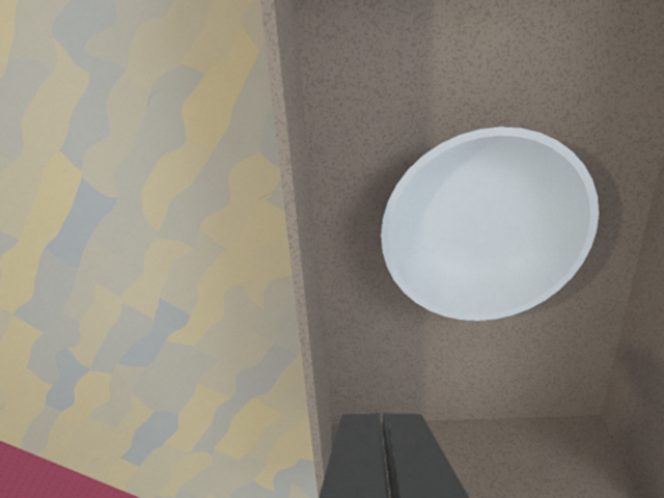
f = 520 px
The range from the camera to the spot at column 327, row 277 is 24.2 centimeters.
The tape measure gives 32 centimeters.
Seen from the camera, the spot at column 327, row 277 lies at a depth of 32 centimeters.
